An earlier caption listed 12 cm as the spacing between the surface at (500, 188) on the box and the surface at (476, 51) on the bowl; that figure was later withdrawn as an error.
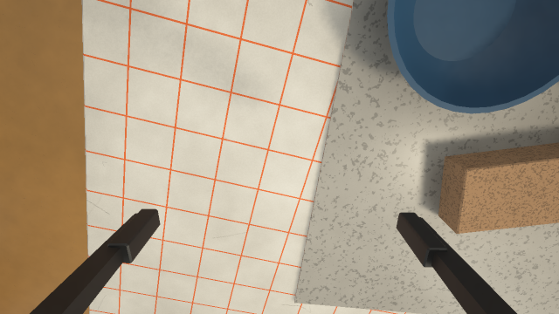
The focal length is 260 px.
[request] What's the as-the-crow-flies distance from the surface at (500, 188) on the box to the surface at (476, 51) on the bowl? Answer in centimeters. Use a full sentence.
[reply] The Euclidean distance from the surface at (500, 188) on the box to the surface at (476, 51) on the bowl measures 8.4cm.
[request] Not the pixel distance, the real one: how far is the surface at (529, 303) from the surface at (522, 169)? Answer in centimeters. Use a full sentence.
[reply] The direct distance between the surface at (529, 303) and the surface at (522, 169) works out to 15.9cm.
